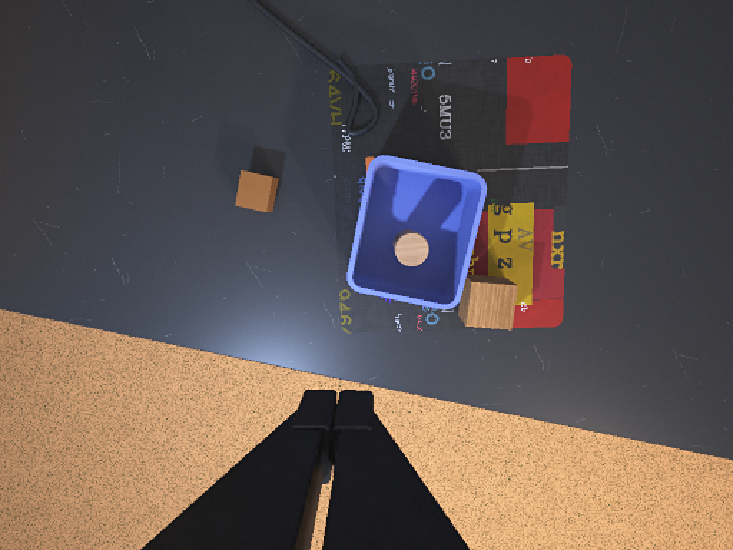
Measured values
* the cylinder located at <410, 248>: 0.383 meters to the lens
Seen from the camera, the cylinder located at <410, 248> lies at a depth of 0.383 meters.
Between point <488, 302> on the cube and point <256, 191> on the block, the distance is 0.243 meters.
